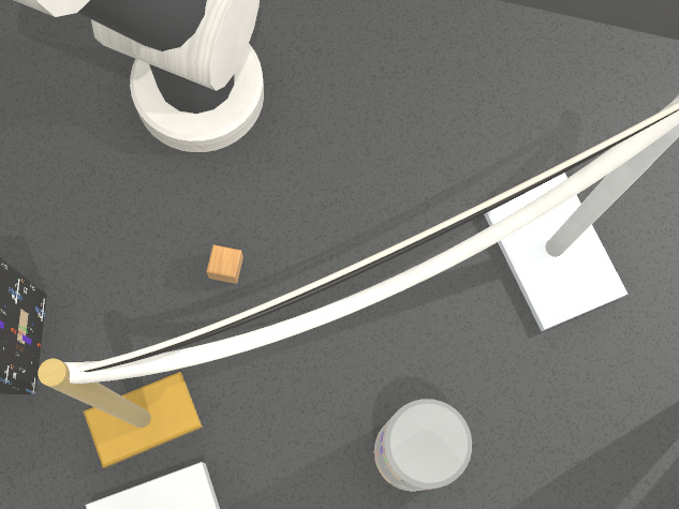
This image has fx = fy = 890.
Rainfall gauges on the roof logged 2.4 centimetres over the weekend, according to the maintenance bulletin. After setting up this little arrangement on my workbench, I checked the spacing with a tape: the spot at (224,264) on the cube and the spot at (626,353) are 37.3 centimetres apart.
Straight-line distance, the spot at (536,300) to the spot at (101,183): 41.9 centimetres.
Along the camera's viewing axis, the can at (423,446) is 66.1 centimetres out.
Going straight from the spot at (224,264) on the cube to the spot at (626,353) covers 37.3 centimetres.
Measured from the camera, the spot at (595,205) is 68.3 centimetres away.
